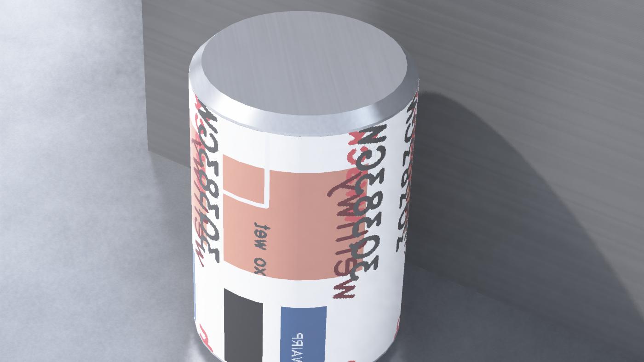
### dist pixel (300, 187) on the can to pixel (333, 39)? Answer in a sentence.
I get 2.2 inches.

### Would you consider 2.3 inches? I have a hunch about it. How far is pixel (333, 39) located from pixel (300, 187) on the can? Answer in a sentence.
My estimate is 2.2 inches.

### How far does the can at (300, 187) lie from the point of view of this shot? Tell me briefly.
Depth: 18.1 inches.

